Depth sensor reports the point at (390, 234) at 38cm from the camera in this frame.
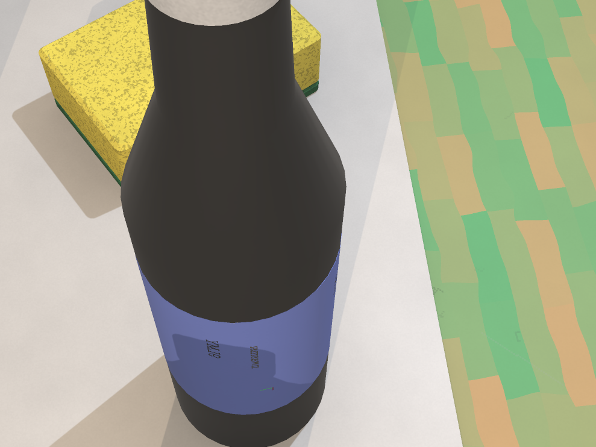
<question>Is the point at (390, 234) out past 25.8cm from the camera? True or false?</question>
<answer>True.</answer>
